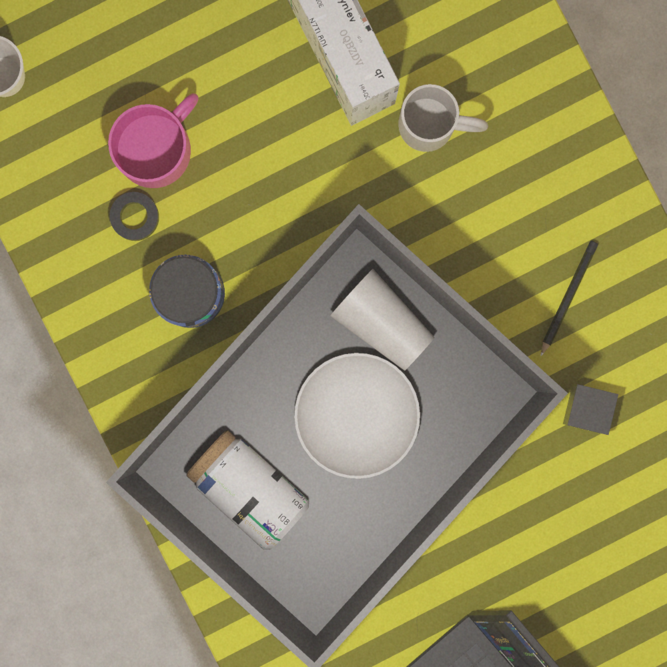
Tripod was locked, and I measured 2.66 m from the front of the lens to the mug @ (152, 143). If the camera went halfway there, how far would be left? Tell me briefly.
Going by the figure you gave, it's 1.33 m.
